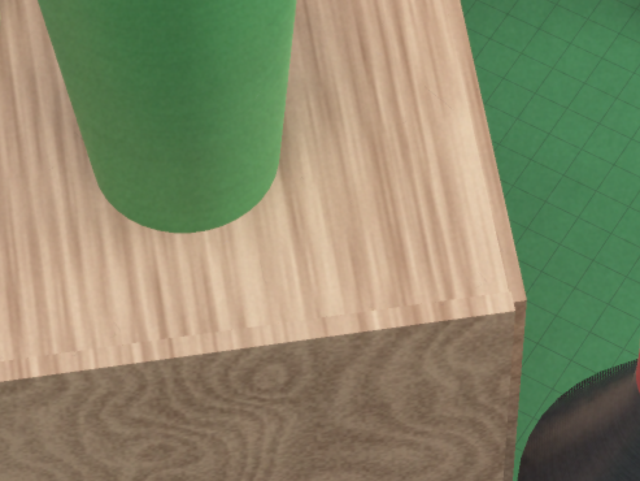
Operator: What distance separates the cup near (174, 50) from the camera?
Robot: 64.9 cm
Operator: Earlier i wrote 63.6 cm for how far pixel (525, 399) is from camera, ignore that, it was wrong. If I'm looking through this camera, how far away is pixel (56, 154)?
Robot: 74 cm
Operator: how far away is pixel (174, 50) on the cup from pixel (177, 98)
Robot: 2.1 cm
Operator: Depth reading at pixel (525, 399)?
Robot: 108.2 cm
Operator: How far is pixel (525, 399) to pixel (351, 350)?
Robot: 37.7 cm
